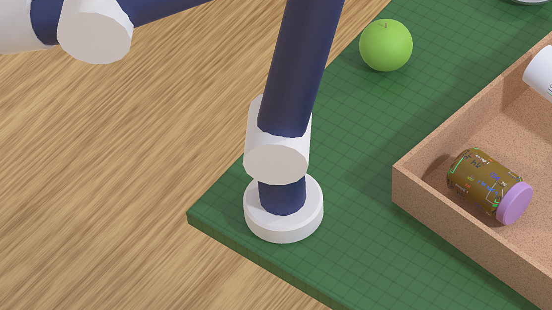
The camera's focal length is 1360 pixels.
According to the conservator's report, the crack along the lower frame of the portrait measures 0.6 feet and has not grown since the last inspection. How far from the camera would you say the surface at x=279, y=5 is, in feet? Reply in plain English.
I'd estimate 10 feet.
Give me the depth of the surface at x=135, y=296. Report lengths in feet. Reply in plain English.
Close to 8.5 feet.
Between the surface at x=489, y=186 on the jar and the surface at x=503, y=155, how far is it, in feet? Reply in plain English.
roughly 0.4 feet
